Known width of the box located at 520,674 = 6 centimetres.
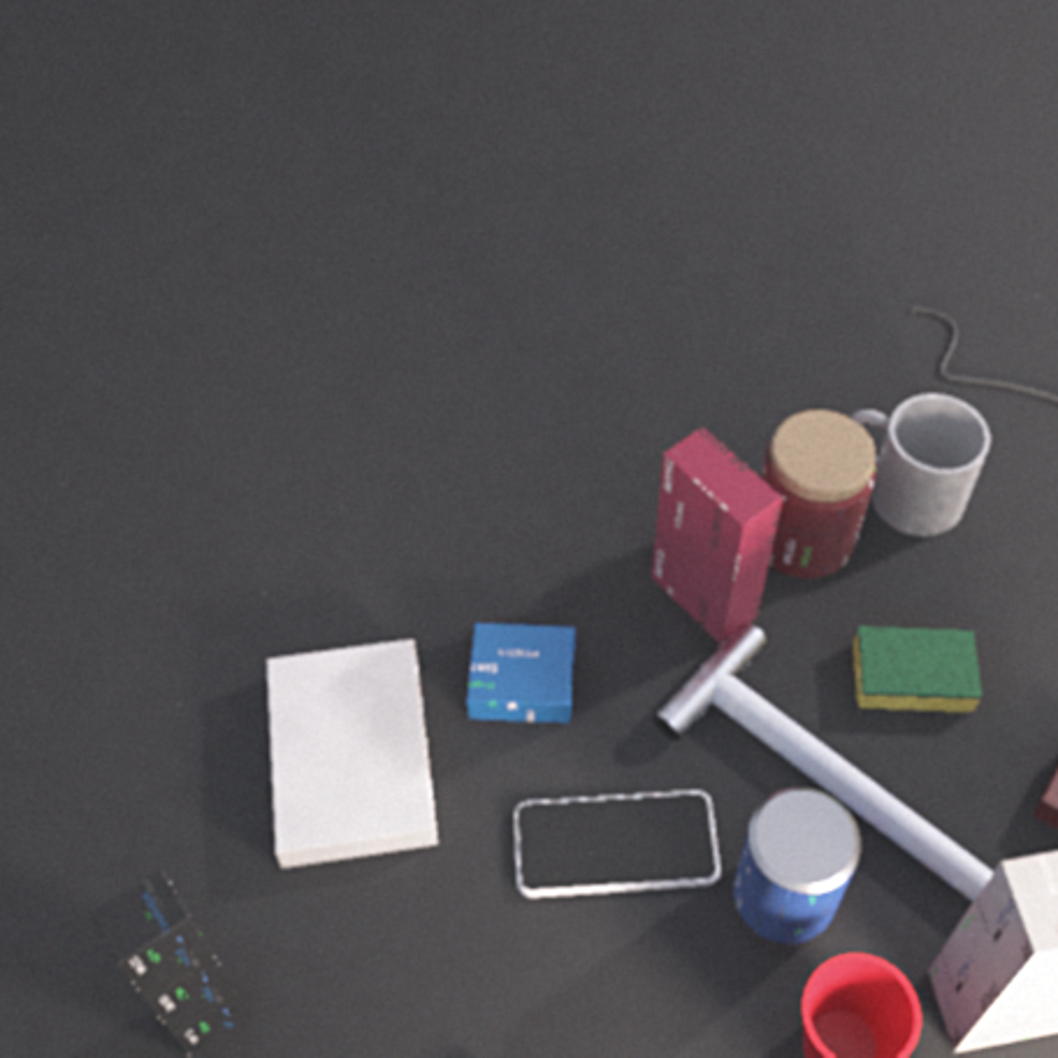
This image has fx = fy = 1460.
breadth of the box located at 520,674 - 6 centimetres.
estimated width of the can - 5.4 centimetres.
